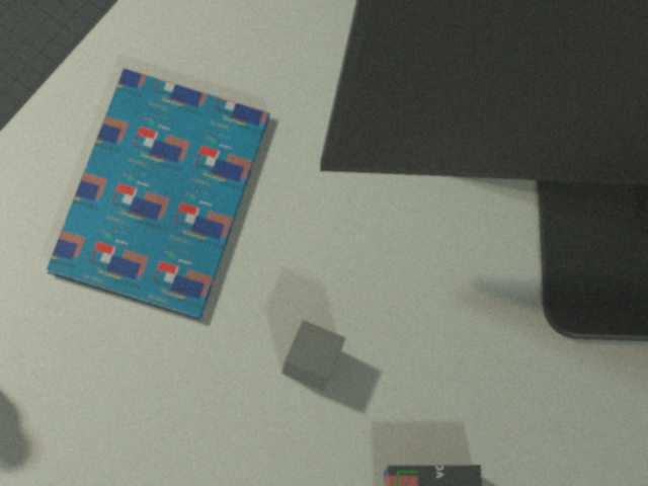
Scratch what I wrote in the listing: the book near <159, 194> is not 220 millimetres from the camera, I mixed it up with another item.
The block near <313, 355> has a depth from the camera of 1173 millimetres.
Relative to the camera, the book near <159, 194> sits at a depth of 1233 millimetres.
